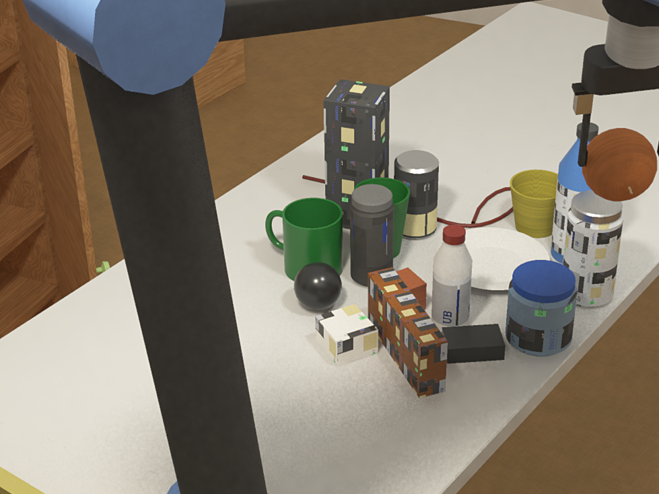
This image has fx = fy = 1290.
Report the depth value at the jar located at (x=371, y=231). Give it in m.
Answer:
1.788 m
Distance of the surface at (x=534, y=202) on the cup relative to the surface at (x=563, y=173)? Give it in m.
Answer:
0.093 m
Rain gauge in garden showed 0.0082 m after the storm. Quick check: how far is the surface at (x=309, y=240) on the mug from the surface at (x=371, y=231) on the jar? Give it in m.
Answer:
0.09 m
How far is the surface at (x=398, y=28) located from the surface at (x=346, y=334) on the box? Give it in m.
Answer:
2.85 m
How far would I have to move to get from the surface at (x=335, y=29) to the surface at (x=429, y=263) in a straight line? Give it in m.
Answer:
2.617 m
